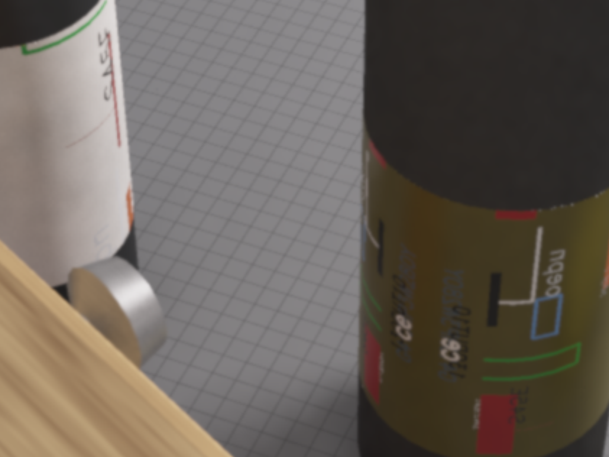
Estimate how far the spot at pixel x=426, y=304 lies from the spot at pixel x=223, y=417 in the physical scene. 13.5 cm.
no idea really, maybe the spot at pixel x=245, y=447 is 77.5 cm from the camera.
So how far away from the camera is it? 73 cm.
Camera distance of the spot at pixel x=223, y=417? 74 cm.
